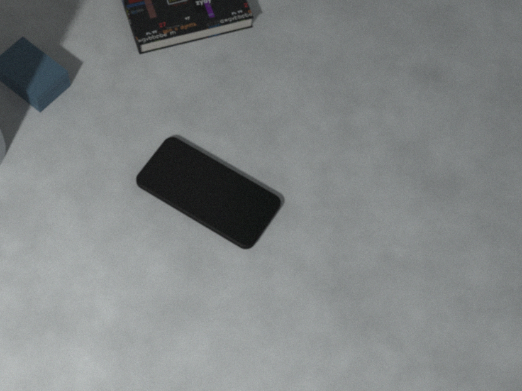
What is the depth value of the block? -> 93 centimeters.
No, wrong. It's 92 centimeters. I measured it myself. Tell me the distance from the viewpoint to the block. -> 92 centimeters.
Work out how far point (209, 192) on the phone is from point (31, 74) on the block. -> 23 centimeters.
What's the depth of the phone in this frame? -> 88 centimeters.
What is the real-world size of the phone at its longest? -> 14 centimeters.
